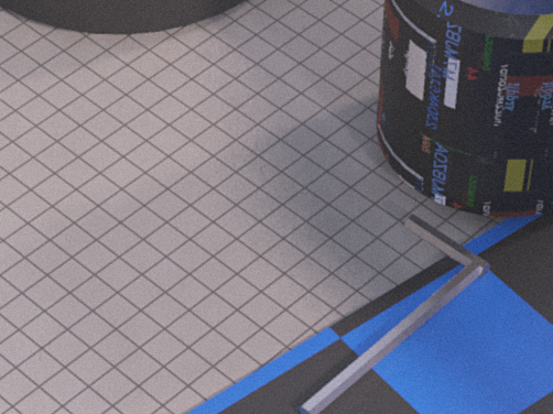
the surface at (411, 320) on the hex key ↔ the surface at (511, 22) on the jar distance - 98 millimetres
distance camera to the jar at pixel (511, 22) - 620 millimetres
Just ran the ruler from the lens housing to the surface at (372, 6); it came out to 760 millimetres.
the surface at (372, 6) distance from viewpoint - 760 millimetres
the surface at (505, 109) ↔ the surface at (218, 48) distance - 139 millimetres
